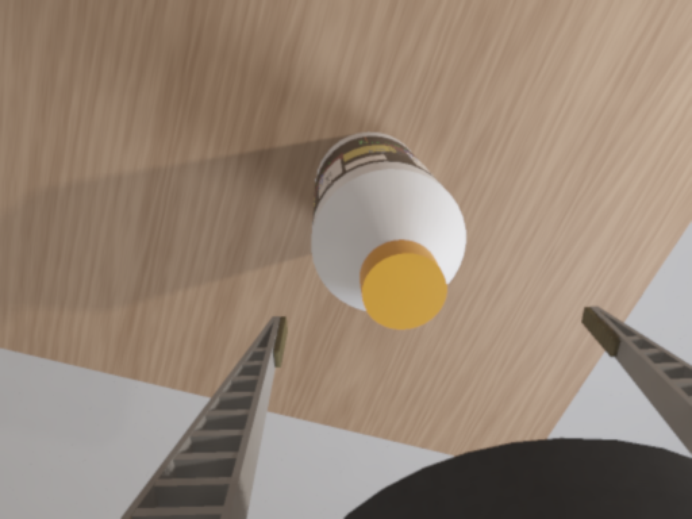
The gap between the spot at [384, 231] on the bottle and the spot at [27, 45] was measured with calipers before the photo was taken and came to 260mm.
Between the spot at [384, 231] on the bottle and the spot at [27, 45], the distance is 260mm.
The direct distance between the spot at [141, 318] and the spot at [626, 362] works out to 331mm.
